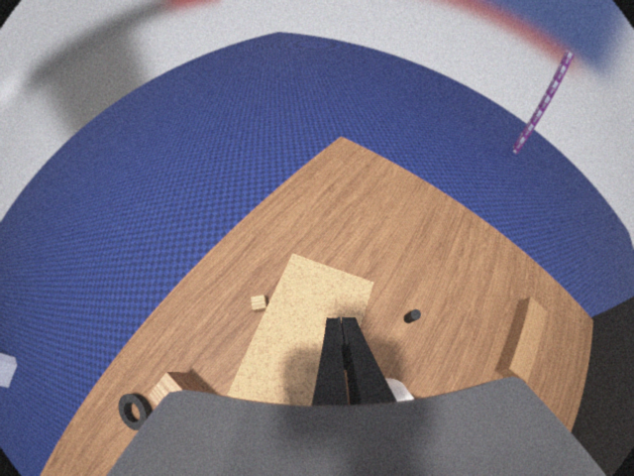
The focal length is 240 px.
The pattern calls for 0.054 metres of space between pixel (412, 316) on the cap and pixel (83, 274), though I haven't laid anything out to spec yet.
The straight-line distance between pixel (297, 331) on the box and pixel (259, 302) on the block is 0.104 metres.
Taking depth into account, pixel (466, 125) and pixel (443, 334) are 2.673 metres apart.
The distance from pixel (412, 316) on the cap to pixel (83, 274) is 1.885 metres.
